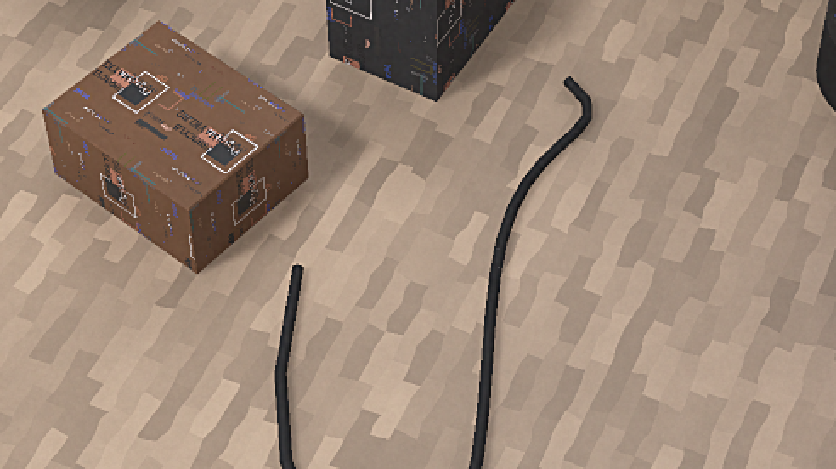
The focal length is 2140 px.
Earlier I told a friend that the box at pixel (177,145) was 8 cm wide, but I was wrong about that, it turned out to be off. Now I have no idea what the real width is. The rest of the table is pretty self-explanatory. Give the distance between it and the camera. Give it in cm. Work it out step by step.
Real size ≈ 10.8 cm
Edges: (85, 77), (270, 209)
Size in pixels = sqrt((270 - 85)^2 + (209 - 77)^2) = 227 px
Depth = focal length * real size / size in pixels = 2140 * 10.8 / 227 = 101.8 cm
